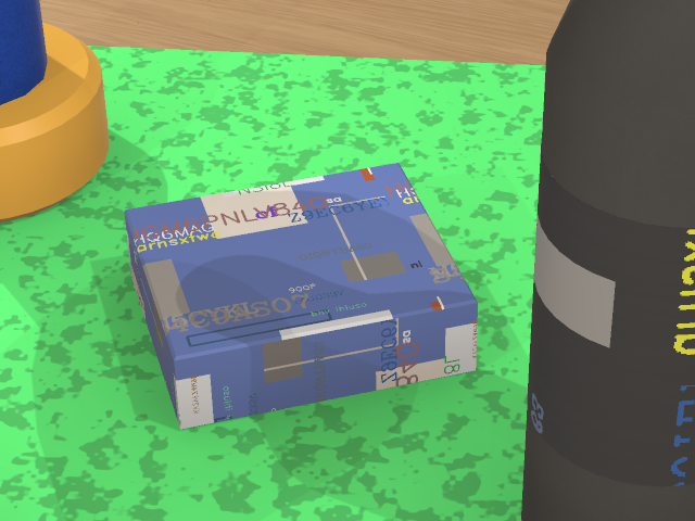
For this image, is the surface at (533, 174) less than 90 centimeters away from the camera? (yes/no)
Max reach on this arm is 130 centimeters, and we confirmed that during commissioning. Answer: yes
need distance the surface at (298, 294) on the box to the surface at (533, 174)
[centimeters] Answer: 13 centimeters
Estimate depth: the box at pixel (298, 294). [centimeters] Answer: 52 centimeters
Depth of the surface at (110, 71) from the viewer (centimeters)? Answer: 67 centimeters
